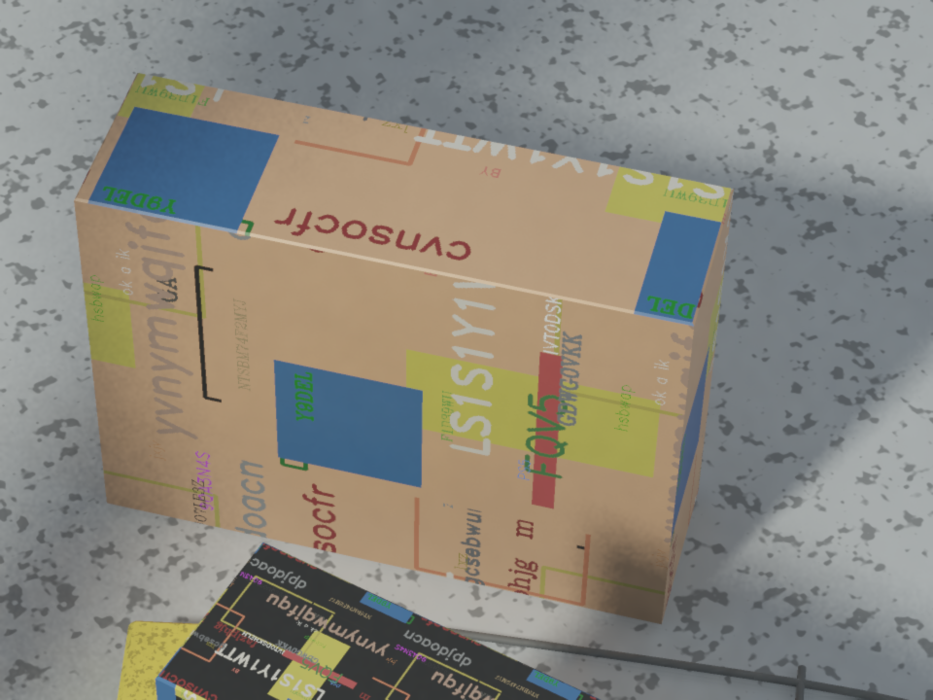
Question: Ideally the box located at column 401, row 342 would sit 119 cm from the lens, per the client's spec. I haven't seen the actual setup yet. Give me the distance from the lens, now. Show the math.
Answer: Physical size ~ 23.0 cm
Endpoints: (84, 286), (707, 408)
Size in pixels = sqrt((707 - 84)**2 + (408 - 286)**2) = 635 px
Focal length ~ 3030 px
Distance from the camera = focal length * physical size / size in pixels = 3030 * 23.0 / 635 = 109.7 cm
